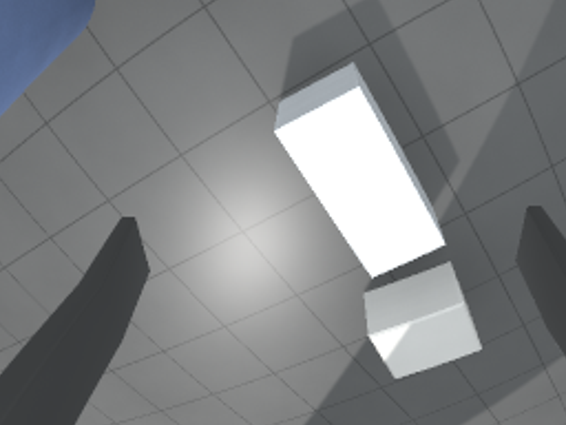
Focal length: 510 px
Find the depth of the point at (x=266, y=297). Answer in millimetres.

about 253 mm

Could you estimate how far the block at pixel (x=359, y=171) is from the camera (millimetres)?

about 180 mm

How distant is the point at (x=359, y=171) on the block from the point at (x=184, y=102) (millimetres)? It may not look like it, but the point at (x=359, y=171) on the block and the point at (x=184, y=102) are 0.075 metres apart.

75 mm

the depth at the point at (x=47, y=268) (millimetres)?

about 255 mm

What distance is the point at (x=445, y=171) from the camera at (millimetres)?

about 209 mm

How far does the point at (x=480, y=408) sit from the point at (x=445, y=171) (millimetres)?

about 184 mm

